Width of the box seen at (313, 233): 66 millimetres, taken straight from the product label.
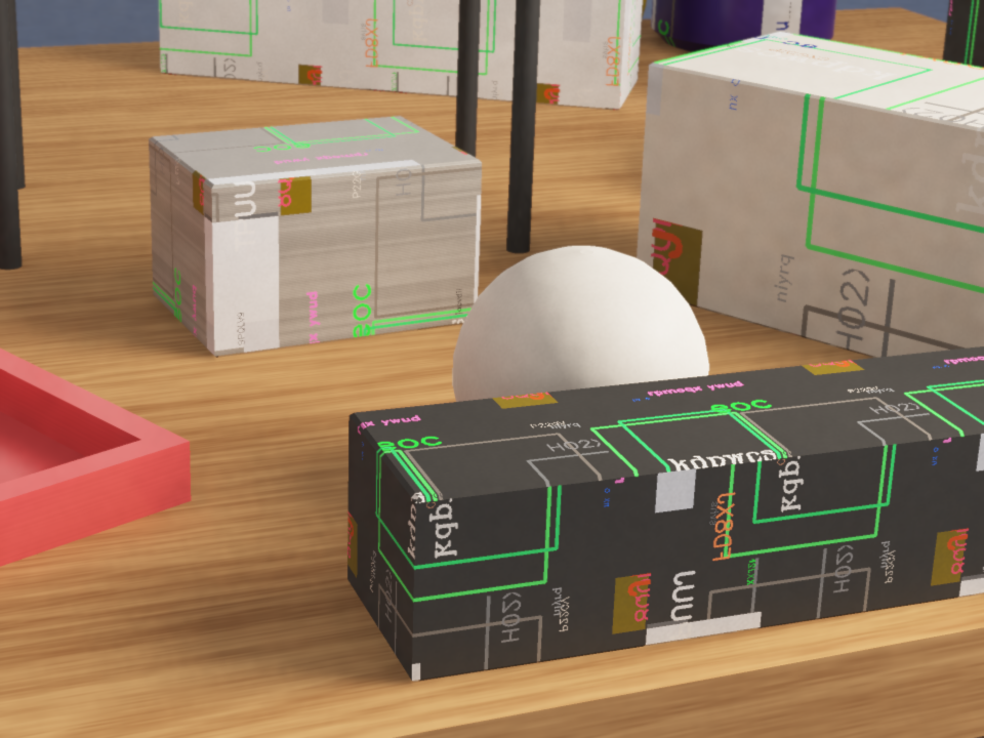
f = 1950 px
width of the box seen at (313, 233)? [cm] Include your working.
Physical span = 6.6 cm (as stated)
No estimate is needed, so the answer is 6.6 cm.
